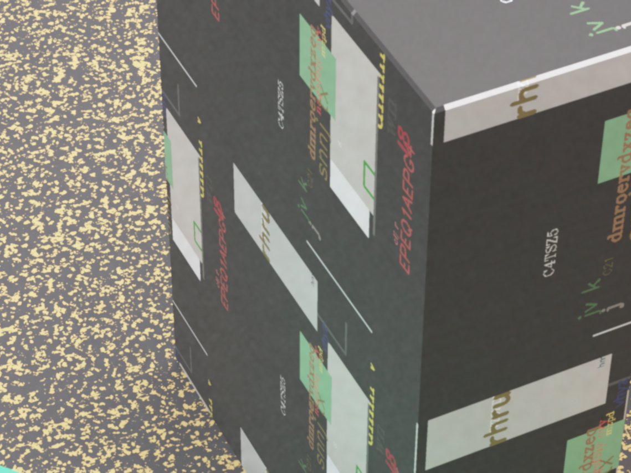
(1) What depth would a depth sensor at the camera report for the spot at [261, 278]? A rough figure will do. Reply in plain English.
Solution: 60cm.
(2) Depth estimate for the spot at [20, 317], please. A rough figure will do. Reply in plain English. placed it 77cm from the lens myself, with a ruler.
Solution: Depth: 77cm.
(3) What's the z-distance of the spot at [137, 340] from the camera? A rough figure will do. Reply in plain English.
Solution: The depth is 76cm.
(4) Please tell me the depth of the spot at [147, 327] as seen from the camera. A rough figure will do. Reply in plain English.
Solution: 77cm from the camera.
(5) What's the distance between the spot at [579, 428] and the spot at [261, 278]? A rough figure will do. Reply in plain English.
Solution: I get 10cm.
